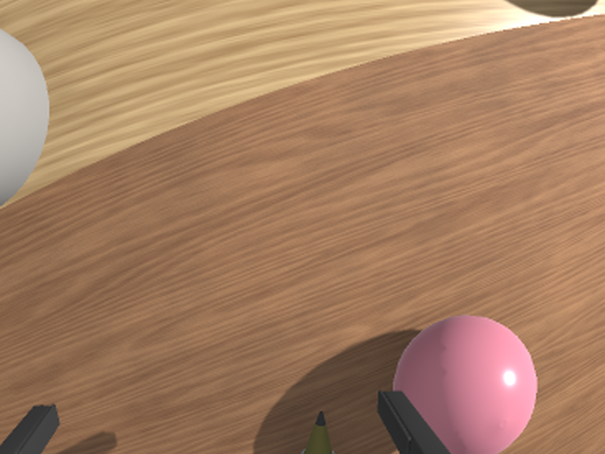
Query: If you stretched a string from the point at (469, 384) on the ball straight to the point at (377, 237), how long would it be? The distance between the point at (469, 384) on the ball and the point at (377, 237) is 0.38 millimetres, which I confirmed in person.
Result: About 67 millimetres, going by the photo. Is 0.38 millimetres a typo?
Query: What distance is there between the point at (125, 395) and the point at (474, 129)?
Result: 181 millimetres.
